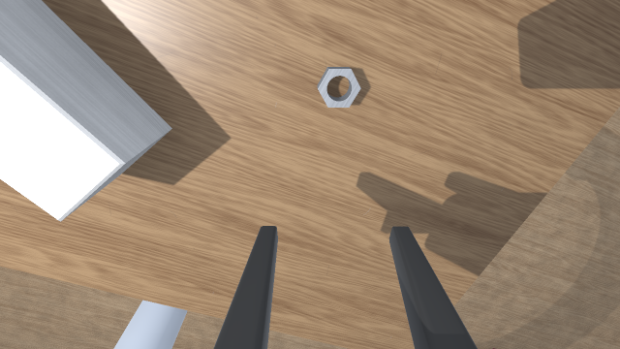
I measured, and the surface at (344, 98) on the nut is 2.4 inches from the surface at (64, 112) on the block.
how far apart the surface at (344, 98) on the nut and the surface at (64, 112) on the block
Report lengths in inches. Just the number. 2.4
